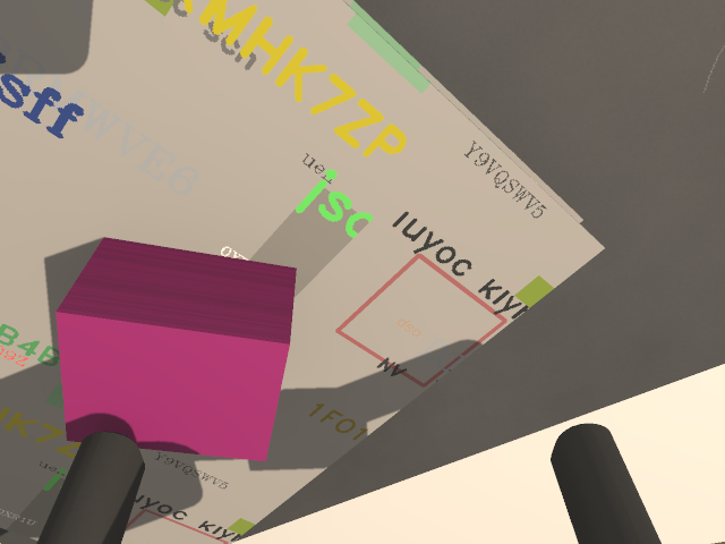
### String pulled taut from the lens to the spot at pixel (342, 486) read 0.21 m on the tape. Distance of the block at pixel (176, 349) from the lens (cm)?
Measured from the camera, the block at pixel (176, 349) is 11.3 cm away.

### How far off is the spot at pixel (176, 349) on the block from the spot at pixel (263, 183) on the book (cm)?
The direct distance between the spot at pixel (263, 183) on the book and the spot at pixel (176, 349) on the block works out to 4 cm.

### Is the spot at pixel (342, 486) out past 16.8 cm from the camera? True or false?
true

